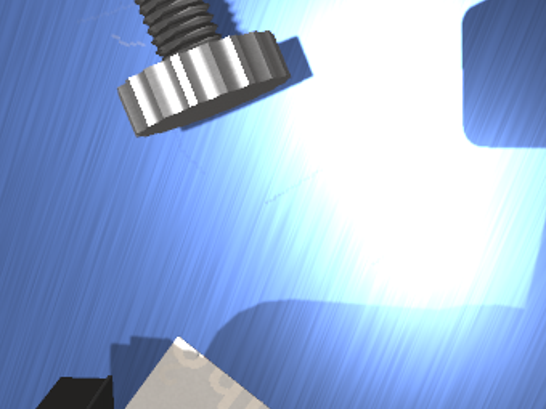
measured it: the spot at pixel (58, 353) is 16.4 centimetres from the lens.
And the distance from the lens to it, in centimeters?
16.4 centimetres

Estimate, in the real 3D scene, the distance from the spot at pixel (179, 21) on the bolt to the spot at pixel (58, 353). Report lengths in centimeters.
approx. 7.8 centimetres

